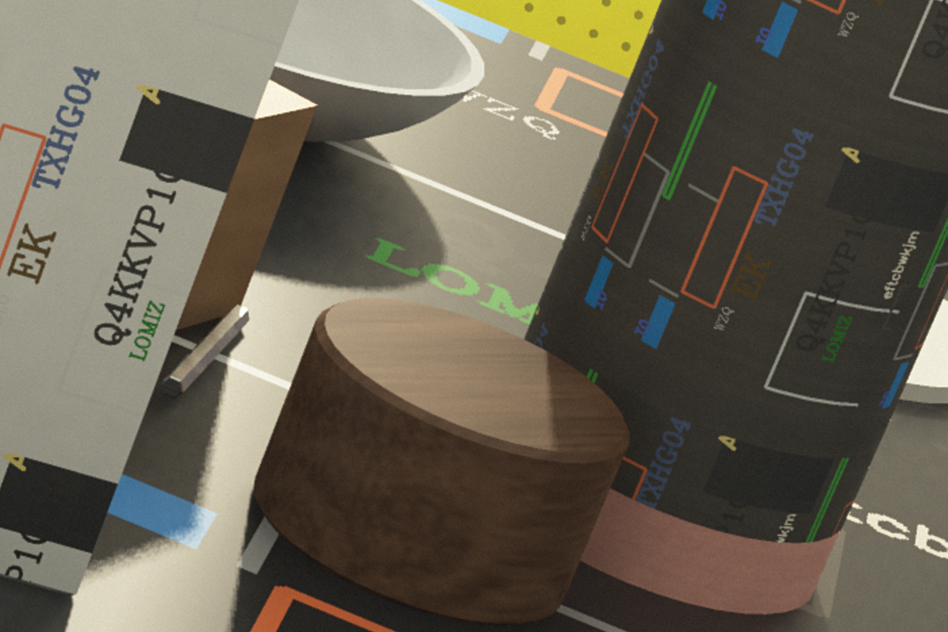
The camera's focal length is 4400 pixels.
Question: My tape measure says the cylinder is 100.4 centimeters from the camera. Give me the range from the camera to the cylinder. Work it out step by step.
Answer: Depth ≈ 100.4 cm (from the question)
No estimate is needed, so the answer is 100.4 cm.
